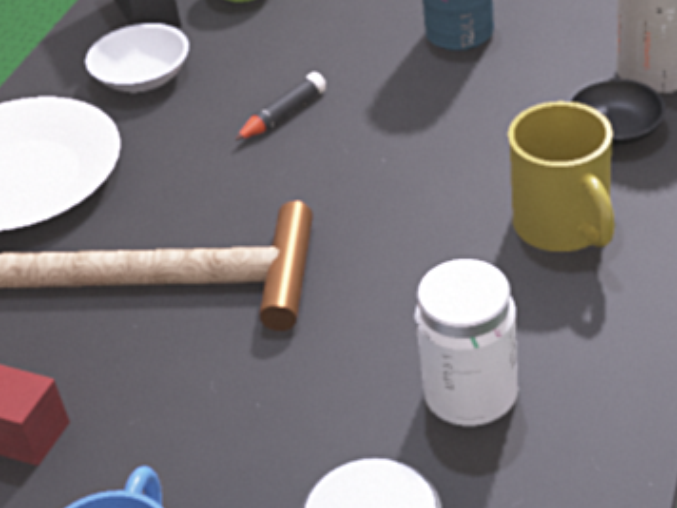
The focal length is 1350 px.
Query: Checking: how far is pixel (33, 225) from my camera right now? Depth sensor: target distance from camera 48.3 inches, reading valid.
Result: That's given as 48.3 inches.
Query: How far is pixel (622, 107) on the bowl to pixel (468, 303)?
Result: 15.5 inches
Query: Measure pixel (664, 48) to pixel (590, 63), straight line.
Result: It comes to 4.1 inches.
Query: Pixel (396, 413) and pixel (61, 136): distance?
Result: Straight line: 18.9 inches.
